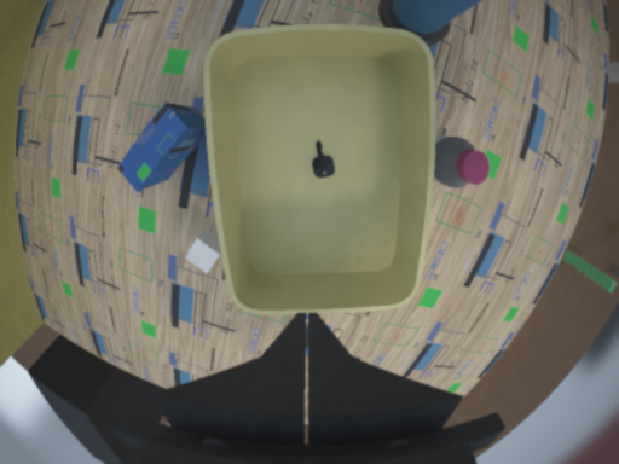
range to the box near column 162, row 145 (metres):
0.22
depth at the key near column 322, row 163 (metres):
0.29
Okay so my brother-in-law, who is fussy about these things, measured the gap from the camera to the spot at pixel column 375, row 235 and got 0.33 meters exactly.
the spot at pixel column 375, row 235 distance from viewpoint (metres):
0.33
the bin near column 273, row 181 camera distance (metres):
0.31
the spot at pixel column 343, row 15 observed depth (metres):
0.24
